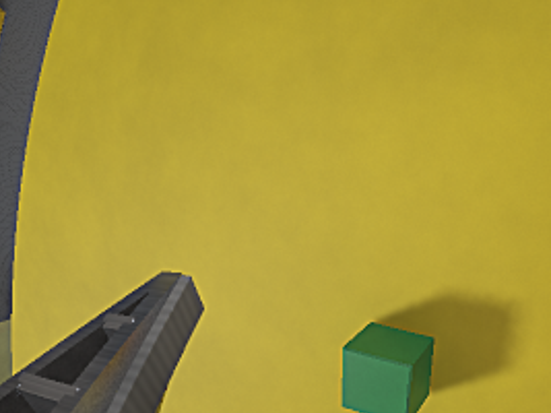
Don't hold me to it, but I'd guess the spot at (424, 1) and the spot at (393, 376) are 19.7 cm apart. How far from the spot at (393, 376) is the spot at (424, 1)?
18.1 cm
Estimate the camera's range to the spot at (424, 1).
25.6 cm
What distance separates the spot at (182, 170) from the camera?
36 cm
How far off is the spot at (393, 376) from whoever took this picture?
26.3 cm
